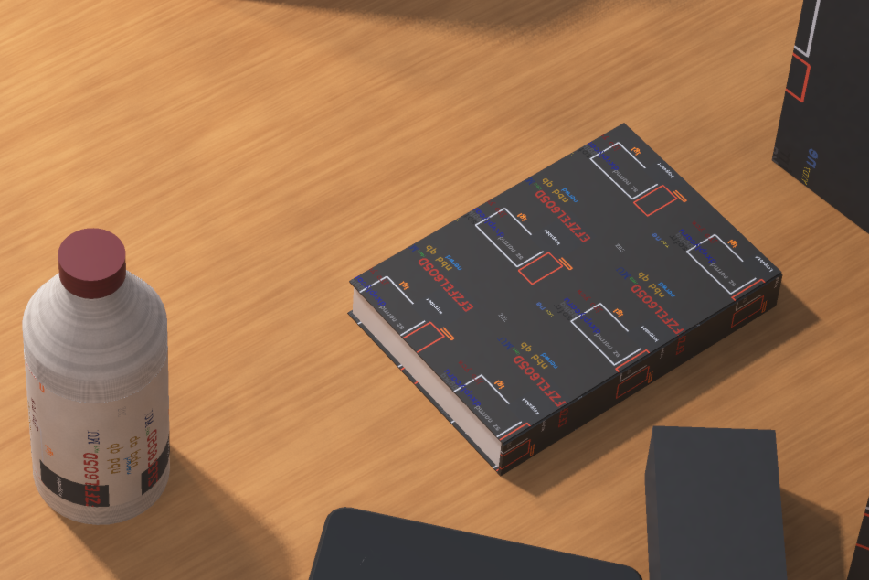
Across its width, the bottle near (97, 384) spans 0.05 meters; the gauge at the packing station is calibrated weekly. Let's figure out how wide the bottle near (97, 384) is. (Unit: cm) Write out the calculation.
Actual size ≈ 5.0 cm (as stated)
No estimate is needed, so the answer is 5.0 cm.
